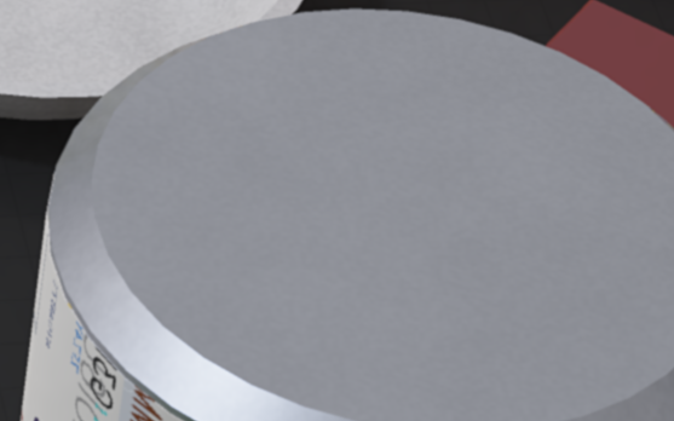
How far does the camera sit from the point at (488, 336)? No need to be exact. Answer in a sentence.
In camera coordinates, the point at (488, 336) has a depth of 49 centimetres.
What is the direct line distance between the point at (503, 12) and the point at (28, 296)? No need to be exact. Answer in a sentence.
Taking depth into account, the point at (503, 12) and the point at (28, 296) are 10 centimetres apart.
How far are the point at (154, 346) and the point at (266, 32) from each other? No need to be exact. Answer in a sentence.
In the real scene, the point at (154, 346) and the point at (266, 32) are separated by 5 centimetres, point to point.
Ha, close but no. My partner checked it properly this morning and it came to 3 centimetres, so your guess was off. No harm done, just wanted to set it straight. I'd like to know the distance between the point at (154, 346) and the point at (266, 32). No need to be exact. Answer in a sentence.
Between the point at (154, 346) and the point at (266, 32), the distance is 3 centimetres.
